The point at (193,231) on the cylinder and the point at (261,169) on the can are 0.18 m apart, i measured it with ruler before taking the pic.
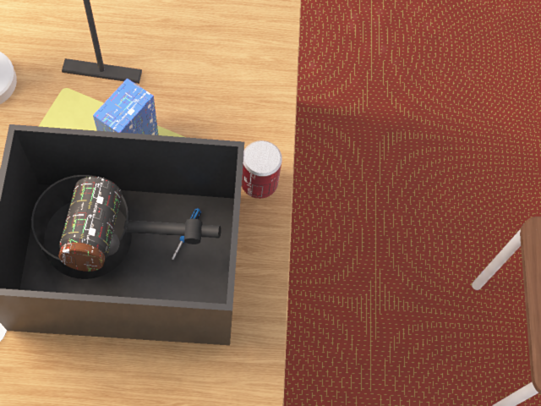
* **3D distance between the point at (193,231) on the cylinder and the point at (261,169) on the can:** 0.18 m
